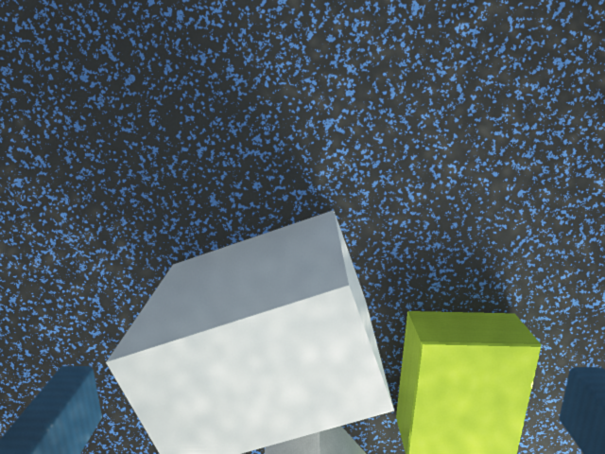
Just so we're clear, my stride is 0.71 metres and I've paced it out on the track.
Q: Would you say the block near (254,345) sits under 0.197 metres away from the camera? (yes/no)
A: yes
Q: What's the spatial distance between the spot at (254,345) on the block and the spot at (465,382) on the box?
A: 0.11 metres
